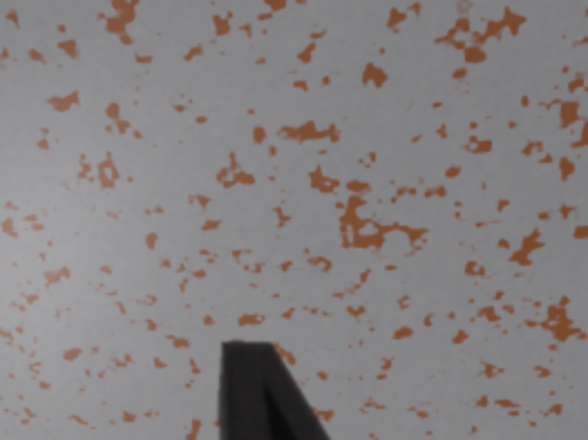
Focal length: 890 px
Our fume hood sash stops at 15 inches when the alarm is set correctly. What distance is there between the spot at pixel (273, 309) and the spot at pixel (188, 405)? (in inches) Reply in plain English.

Measured in 3D, the distance from the spot at pixel (273, 309) to the spot at pixel (188, 405) is 2.5 inches.

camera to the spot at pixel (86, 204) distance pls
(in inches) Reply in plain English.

The z-distance from the camera to the spot at pixel (86, 204) is 12.4 inches.

